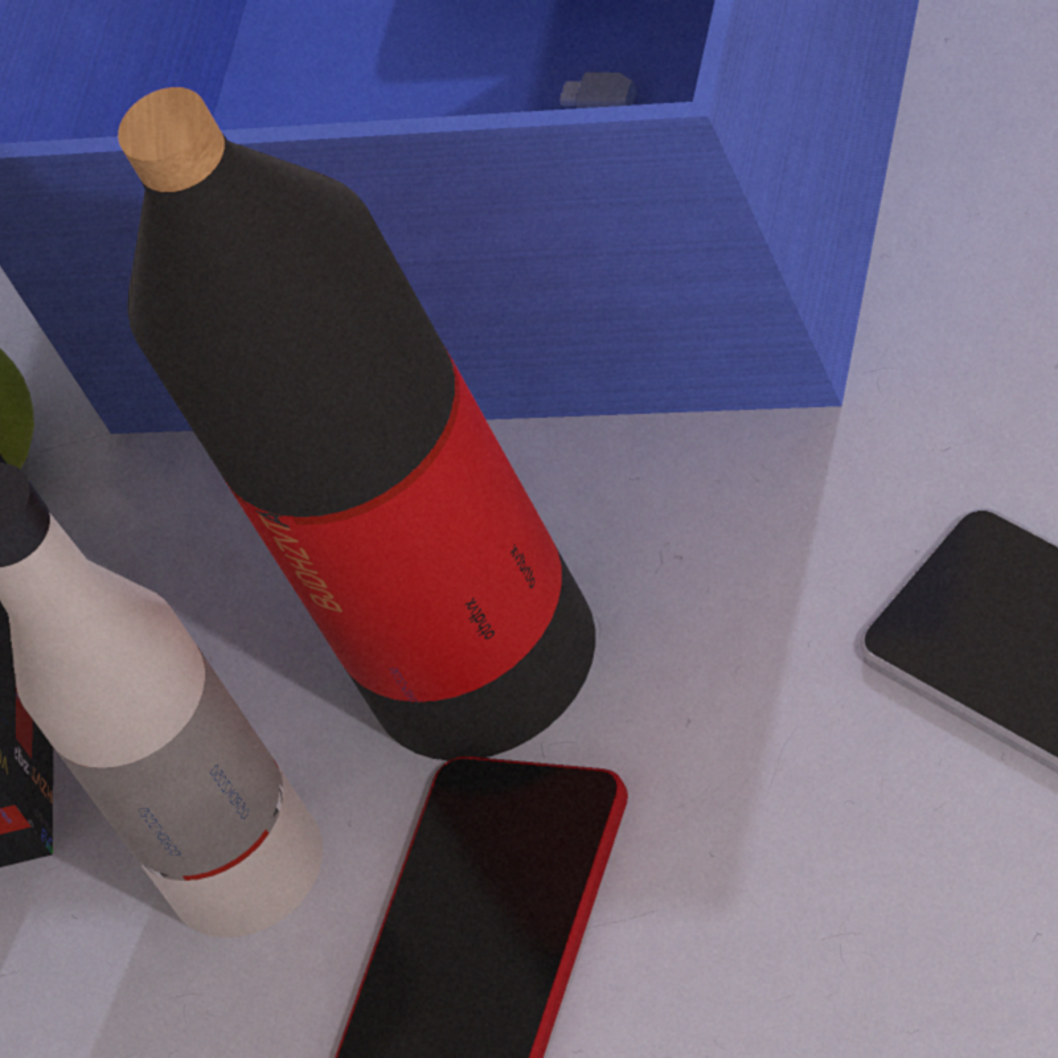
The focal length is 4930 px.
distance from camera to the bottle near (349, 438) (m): 1.63
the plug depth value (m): 1.93
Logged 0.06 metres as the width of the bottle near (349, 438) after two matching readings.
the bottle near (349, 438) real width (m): 0.06
